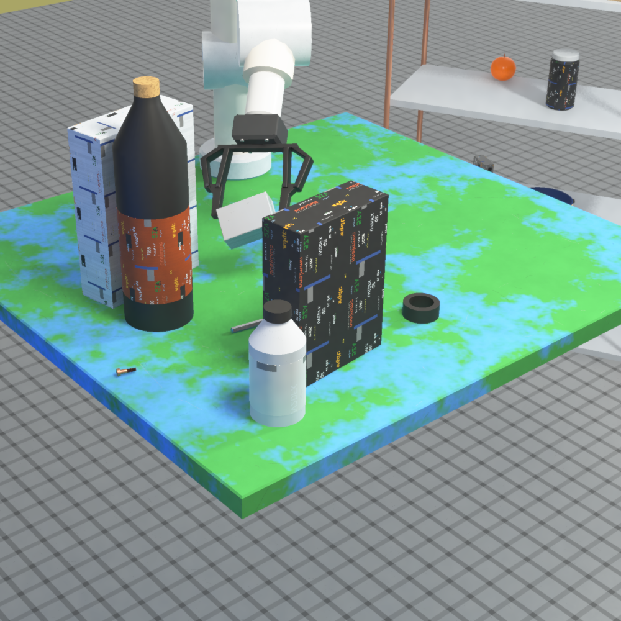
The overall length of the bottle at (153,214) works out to 1 ft.
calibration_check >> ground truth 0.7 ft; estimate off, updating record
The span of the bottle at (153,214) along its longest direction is 0.7 ft.
